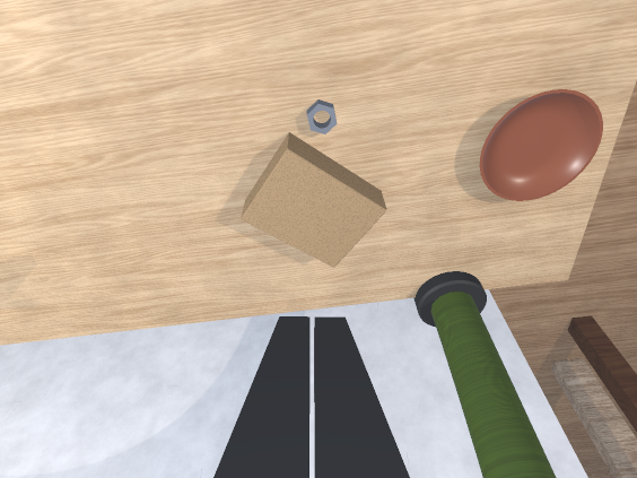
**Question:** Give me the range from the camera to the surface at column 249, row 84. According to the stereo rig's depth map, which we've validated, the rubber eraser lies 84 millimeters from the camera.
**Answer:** 358 millimeters

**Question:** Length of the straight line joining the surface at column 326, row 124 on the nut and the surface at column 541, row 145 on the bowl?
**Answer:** 218 millimeters

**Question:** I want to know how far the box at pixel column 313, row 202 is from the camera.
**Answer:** 385 millimeters

